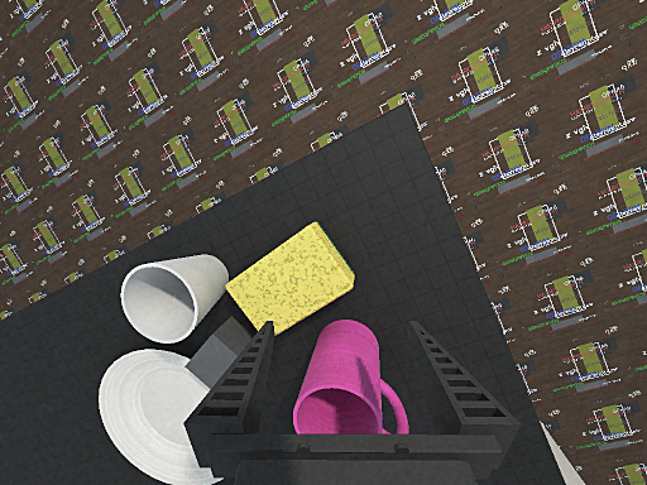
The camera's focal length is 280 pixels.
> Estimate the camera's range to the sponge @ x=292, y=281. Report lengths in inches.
10.3
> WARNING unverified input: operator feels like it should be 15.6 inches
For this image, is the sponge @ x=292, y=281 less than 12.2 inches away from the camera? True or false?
true
